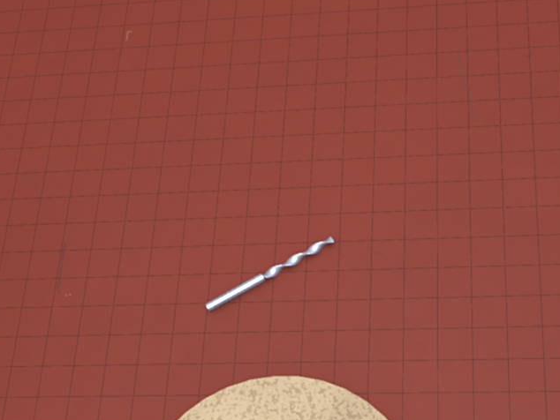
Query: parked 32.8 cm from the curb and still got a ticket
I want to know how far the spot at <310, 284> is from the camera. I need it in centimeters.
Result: 45 centimeters
